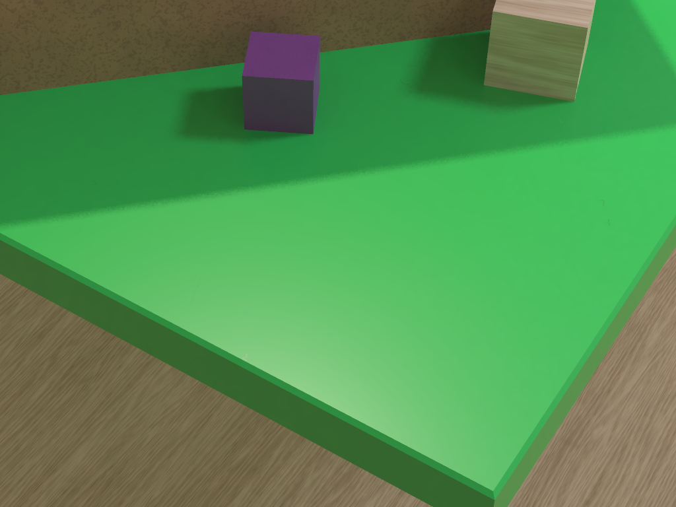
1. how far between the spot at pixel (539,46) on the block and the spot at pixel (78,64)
Approx. 22.3cm
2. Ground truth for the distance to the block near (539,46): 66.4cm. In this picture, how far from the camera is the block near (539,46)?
66.4cm
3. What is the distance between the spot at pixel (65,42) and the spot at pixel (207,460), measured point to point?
Approx. 75cm
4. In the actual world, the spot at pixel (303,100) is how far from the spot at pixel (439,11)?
Approx. 10.2cm
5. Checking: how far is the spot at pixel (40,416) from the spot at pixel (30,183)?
Approx. 78.7cm
